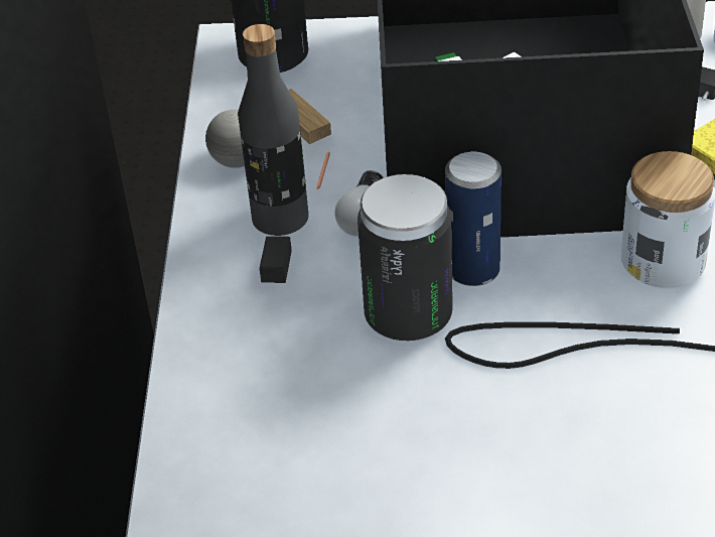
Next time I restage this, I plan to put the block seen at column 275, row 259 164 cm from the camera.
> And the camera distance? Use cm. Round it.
The camera is separated from the block seen at column 275, row 259 by 144 cm.
